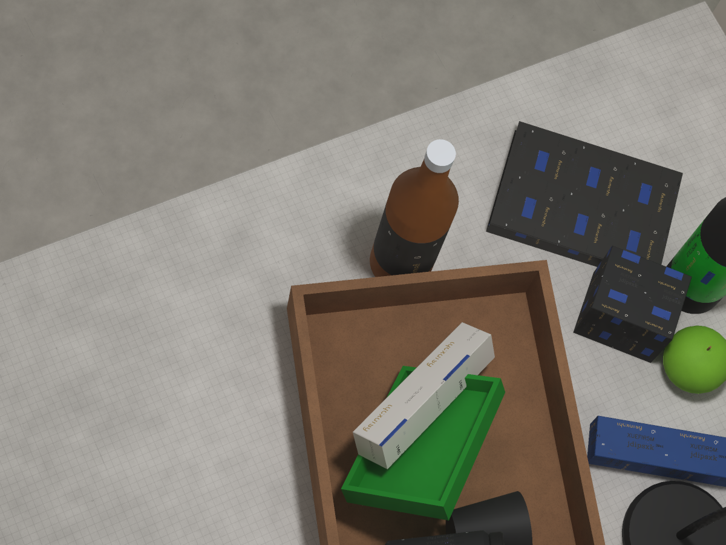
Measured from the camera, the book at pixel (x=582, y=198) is 1.9 meters away.
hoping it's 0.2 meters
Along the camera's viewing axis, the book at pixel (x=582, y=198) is 1.9 meters out.
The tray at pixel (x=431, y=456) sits 1.7 meters from the camera.
